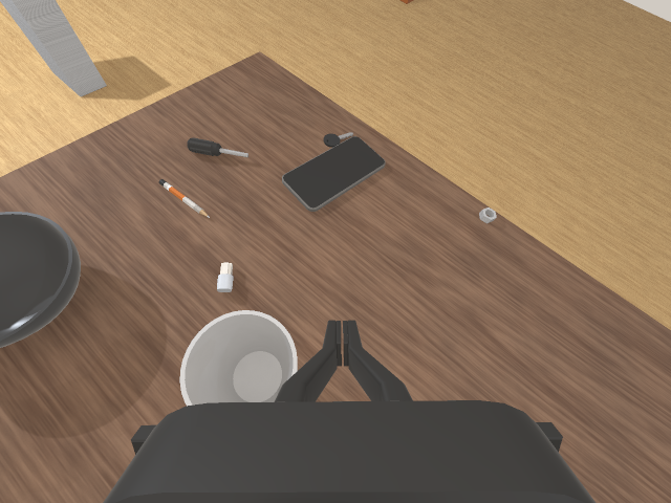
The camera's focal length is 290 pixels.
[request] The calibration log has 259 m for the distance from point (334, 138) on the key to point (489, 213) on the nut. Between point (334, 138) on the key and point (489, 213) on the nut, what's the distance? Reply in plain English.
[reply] Roughly 259 mm. The 259 m figure must have the wrong number or unit.
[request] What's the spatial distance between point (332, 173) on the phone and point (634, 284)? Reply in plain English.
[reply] Around 1711 mm.
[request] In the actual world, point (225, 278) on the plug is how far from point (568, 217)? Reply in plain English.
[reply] Close to 1782 mm.
